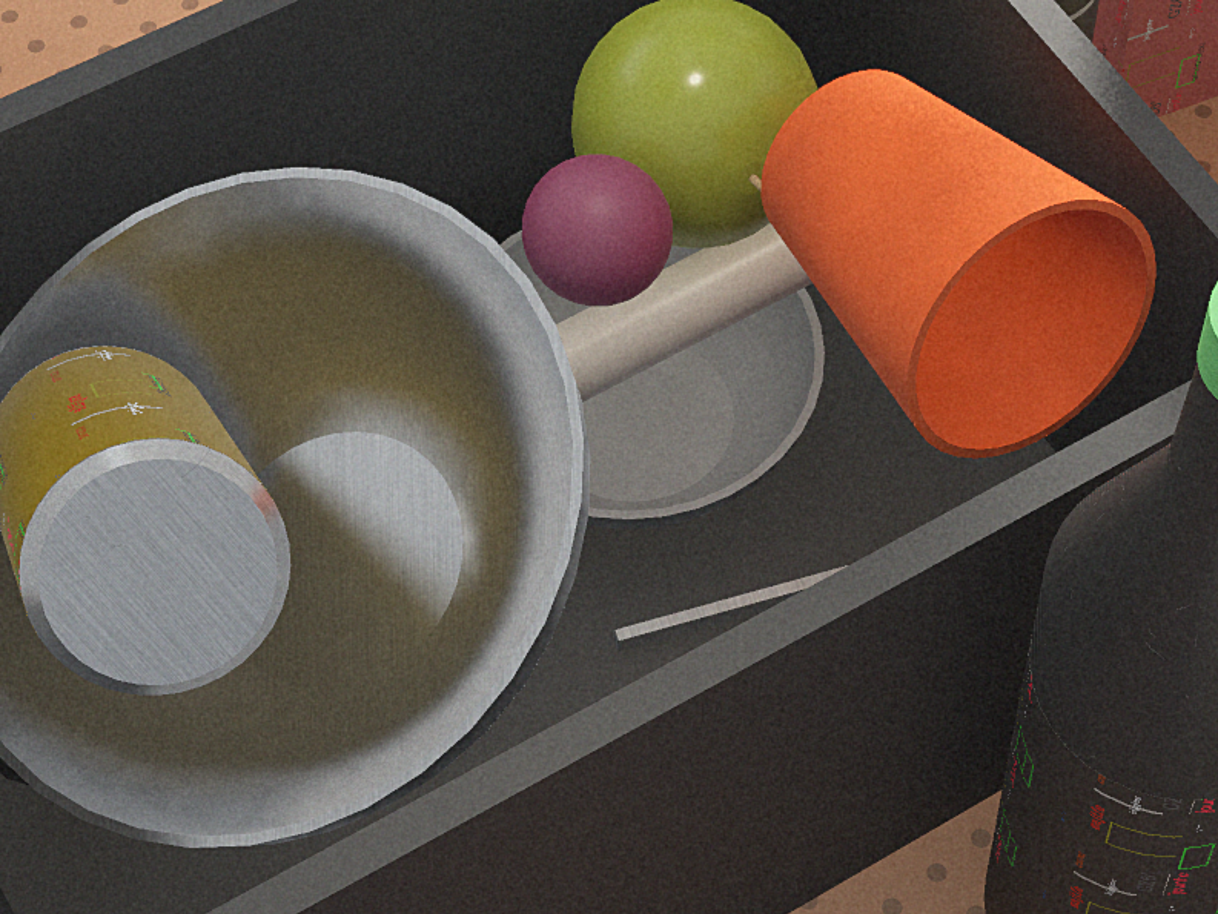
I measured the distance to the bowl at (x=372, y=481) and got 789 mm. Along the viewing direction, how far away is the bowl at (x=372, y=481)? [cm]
78.9 centimetres
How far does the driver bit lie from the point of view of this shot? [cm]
around 85.7 centimetres
